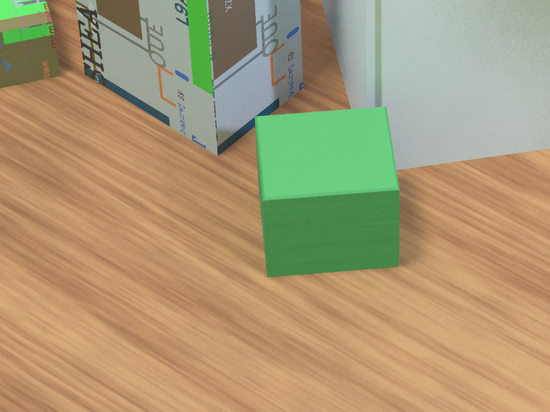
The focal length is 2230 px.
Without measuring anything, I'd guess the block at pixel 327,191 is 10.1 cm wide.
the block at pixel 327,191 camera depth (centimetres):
95.3
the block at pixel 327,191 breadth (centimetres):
6
